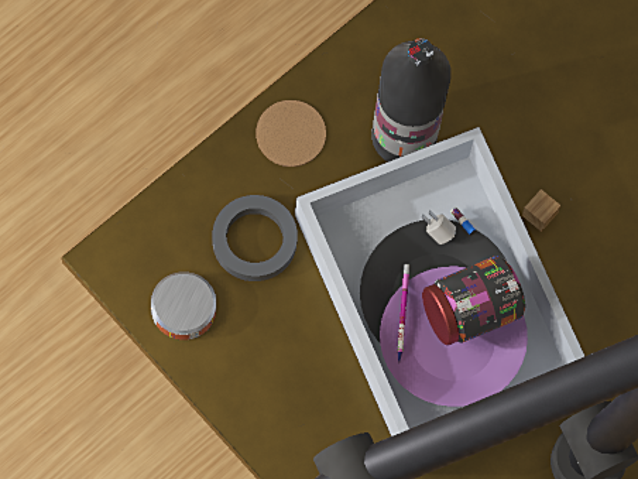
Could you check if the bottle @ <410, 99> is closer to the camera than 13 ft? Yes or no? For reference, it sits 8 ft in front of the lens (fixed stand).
Yes.
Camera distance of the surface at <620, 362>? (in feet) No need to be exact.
7 ft.
